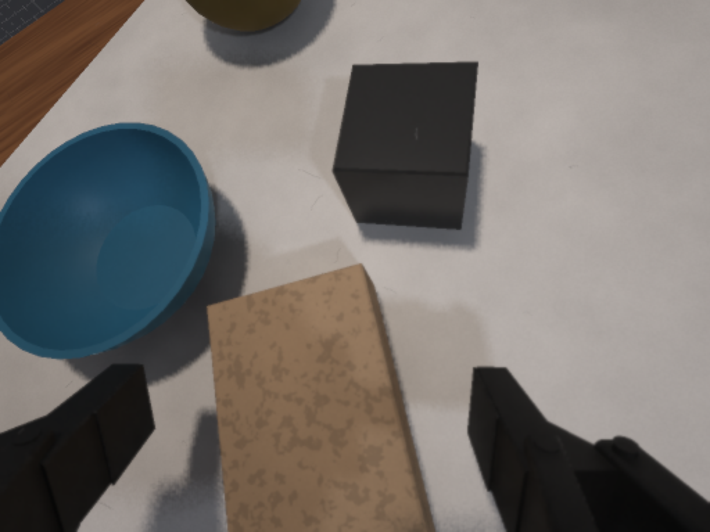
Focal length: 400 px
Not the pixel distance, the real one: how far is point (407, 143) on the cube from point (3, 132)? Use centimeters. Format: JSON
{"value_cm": 24.1}
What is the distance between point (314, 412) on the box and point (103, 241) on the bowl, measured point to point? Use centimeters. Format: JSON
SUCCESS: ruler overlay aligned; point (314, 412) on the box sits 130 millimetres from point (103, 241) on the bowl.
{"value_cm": 13}
